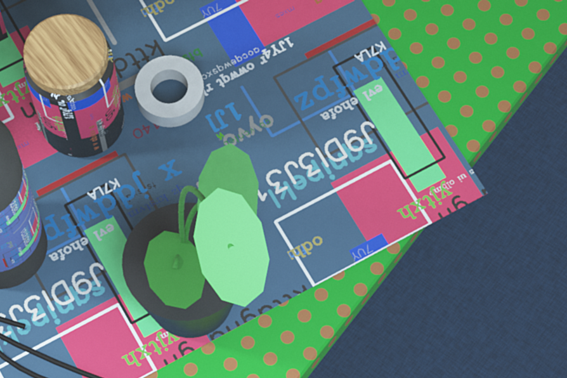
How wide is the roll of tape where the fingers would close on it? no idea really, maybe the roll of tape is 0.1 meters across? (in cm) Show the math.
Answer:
Distance ≈ 154.6 cm
Edges: (135, 91), (203, 91)
Apparent size = 203 − 135 = 68 px
Focal length ≈ 1830 px
Physical size = distance × apparent size / focal length = 154.6 × 68 / 1830 = 5.7 cm
